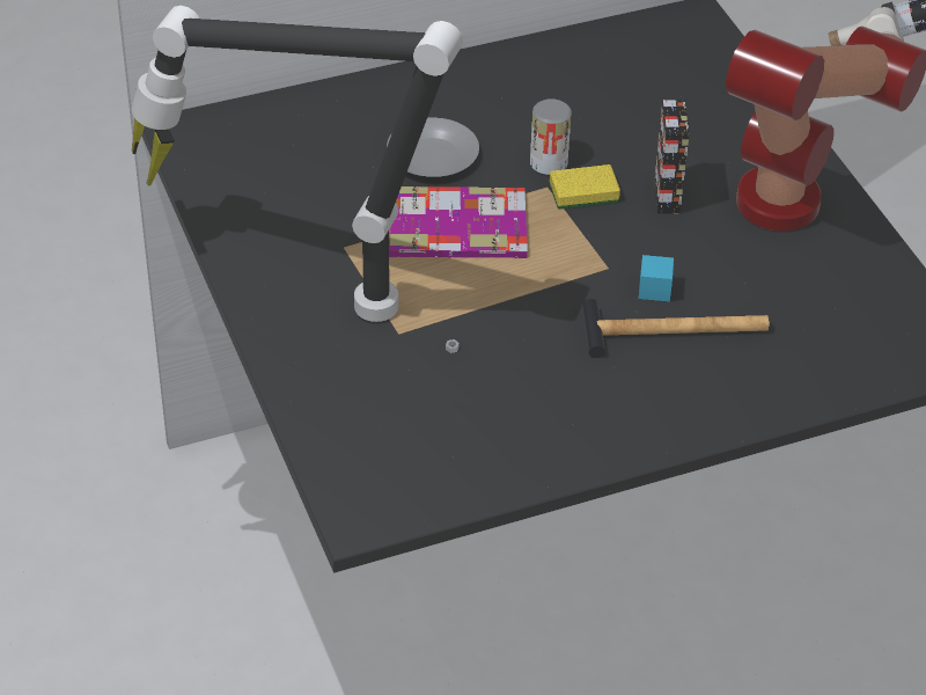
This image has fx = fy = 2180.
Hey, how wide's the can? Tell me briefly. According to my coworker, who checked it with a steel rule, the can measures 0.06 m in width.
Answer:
0.06 m
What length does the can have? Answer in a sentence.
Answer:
It's 0.12 m long.
